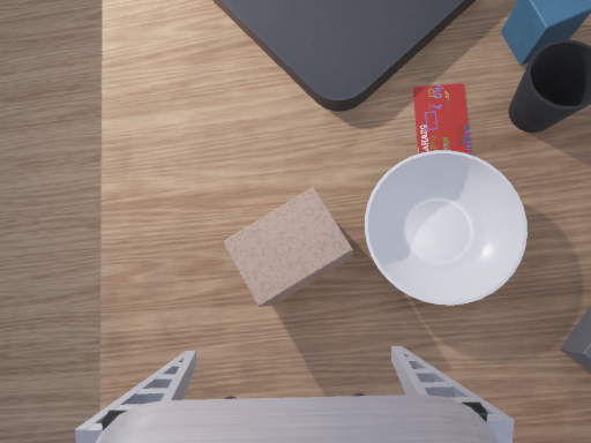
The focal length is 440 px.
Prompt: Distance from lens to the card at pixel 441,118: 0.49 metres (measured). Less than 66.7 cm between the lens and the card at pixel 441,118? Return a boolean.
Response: true

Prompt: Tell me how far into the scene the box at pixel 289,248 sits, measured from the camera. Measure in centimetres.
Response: approx. 40.9 cm

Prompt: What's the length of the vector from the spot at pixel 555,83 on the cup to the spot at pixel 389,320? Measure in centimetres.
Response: approx. 29.9 cm

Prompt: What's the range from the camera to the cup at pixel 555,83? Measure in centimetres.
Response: approx. 45.6 cm

